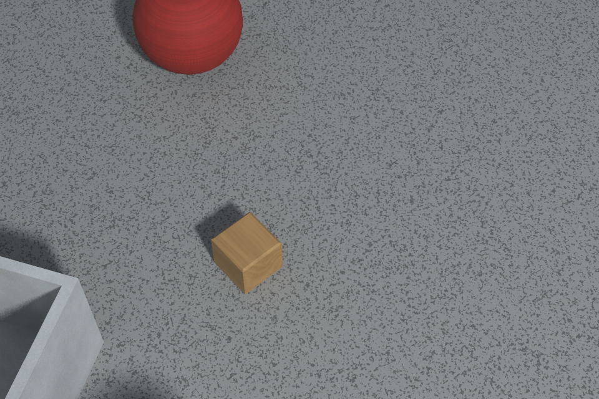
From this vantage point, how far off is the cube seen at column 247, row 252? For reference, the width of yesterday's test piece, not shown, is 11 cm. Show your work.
Real size ~ 3.8 cm
Edges: (222, 271), (272, 233)
Size in the image = sqrt((272 - 222)**2 + (271 - 233)**2) = 63 px
Focal length ~ 970 px
Depth = focal length * real size / size in the image = 970 * 3.8 / 63 = 58.5 cm
